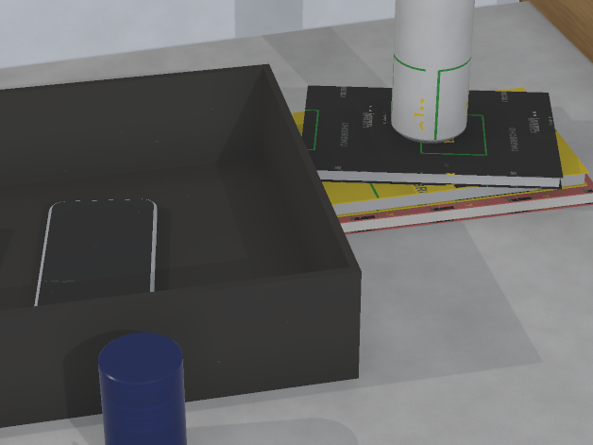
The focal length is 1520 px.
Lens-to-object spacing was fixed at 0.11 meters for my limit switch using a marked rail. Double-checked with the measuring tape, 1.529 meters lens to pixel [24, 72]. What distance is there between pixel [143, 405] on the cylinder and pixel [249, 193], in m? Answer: Approximately 0.375 m
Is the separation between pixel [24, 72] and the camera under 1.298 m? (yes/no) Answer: No
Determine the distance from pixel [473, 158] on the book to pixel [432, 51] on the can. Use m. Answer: Approximately 0.102 m
